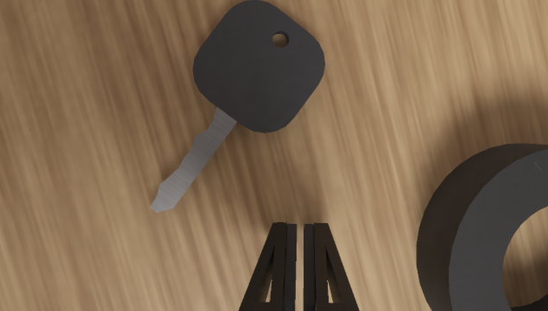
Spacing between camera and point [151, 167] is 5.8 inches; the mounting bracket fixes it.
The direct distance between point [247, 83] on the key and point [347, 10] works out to 1.6 inches.
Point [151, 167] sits 5.8 inches from the camera.
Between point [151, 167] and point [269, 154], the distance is 1.4 inches.
